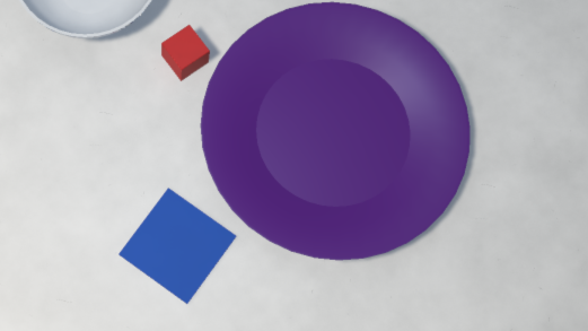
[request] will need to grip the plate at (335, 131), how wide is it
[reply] 26.7 cm
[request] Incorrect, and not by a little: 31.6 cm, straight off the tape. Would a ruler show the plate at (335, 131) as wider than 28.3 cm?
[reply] yes
